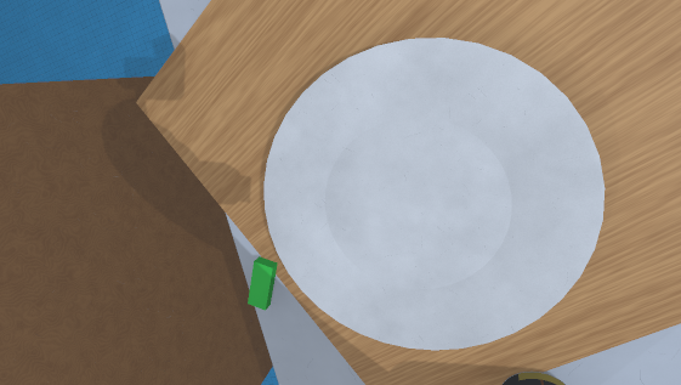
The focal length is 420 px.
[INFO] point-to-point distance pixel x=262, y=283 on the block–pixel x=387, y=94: 20.2 cm
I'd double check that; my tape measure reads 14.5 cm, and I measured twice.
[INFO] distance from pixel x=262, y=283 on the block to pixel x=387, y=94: 14.5 cm
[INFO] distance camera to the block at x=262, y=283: 27.5 cm
